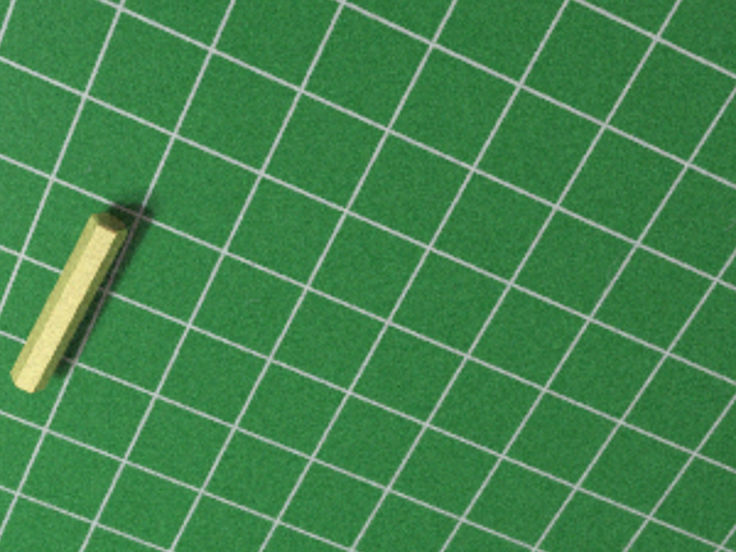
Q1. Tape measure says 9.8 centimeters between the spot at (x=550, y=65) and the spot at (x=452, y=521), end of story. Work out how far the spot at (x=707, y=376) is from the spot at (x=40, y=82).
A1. ~13.9 centimeters.

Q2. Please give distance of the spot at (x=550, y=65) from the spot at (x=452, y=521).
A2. 9.8 centimeters.

